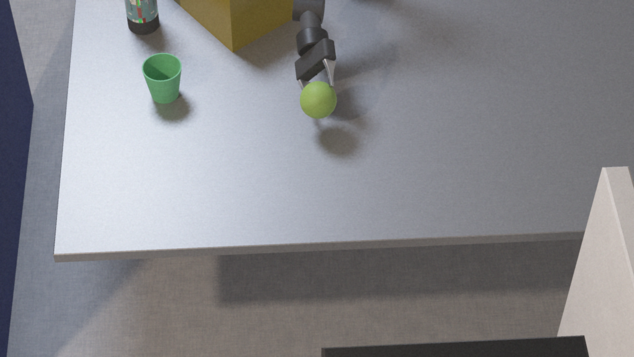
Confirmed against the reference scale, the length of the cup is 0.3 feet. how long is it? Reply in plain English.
The longest visible dimension of the cup is 0.3 feet.

